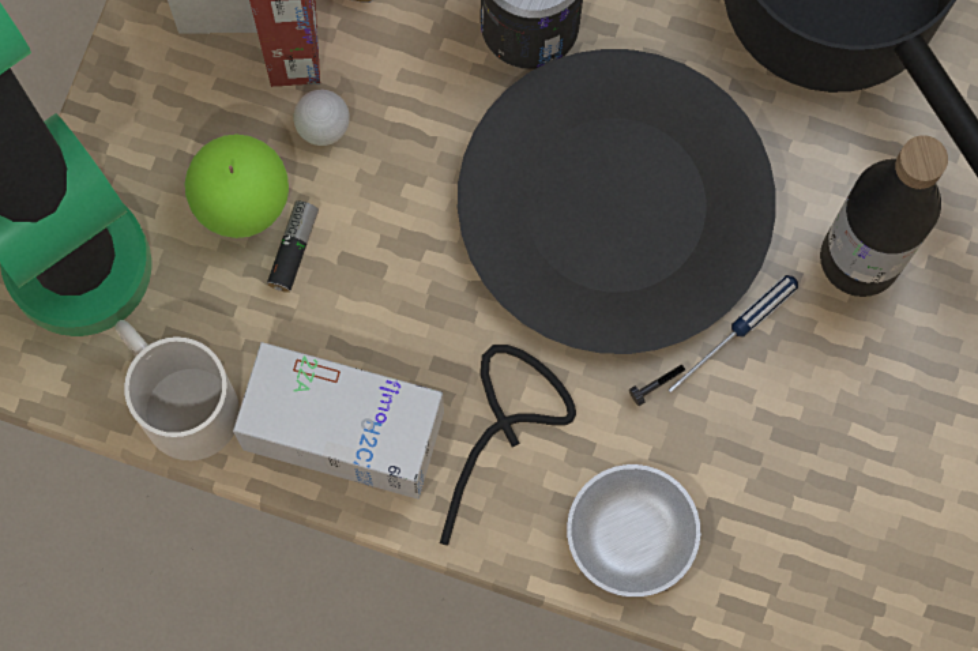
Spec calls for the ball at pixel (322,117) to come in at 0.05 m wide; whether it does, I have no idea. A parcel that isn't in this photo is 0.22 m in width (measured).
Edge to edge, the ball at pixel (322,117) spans 0.04 m.
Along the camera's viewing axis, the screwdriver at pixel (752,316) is 1.6 m out.
